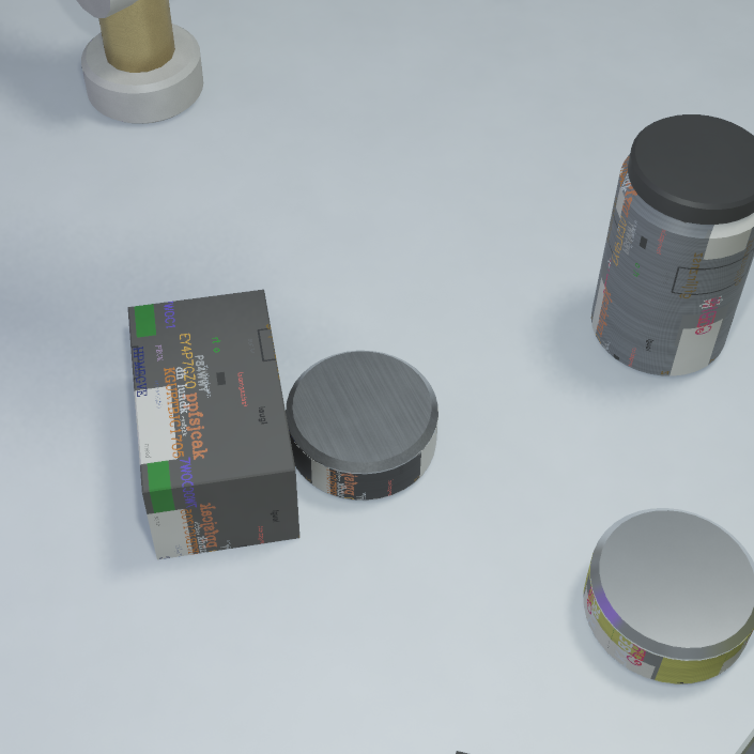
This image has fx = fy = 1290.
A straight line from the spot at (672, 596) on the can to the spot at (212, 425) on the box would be 25 centimetres long.
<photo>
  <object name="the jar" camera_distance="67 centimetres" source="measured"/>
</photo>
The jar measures 8 centimetres across.
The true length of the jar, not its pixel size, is 15 centimetres.
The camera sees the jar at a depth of 67 centimetres.
